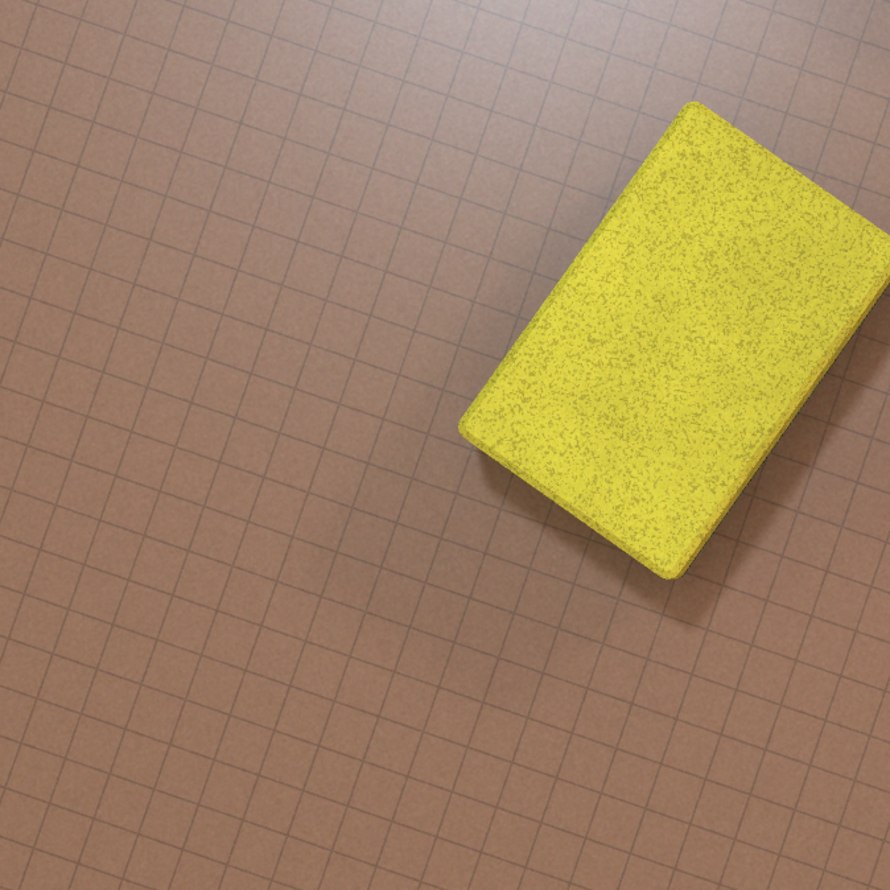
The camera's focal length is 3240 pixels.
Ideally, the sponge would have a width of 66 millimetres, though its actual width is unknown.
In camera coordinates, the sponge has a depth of 831 millimetres.
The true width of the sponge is 69 millimetres.
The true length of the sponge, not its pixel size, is 105 millimetres.
